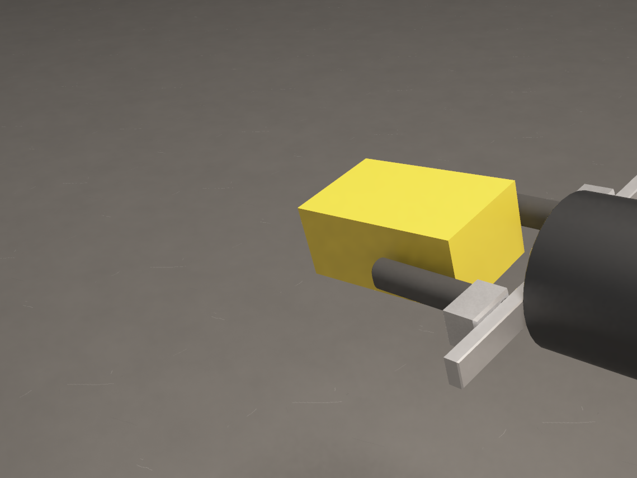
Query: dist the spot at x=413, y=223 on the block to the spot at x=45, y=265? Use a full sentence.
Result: From the spot at x=413, y=223 on the block to the spot at x=45, y=265 it is 0.665 meters.
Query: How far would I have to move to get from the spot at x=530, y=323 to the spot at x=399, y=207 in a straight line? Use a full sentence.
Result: Between the spot at x=530, y=323 and the spot at x=399, y=207, the distance is 0.075 meters.
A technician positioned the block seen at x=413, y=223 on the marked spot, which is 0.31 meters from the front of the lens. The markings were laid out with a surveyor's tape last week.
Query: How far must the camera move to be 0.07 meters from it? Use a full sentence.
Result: That would be 0.24 meters.
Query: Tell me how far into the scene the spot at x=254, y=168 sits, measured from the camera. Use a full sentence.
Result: The camera is separated from the spot at x=254, y=168 by 1.09 meters.
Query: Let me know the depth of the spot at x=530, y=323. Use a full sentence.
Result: Measured from the camera, the spot at x=530, y=323 is 0.274 meters away.
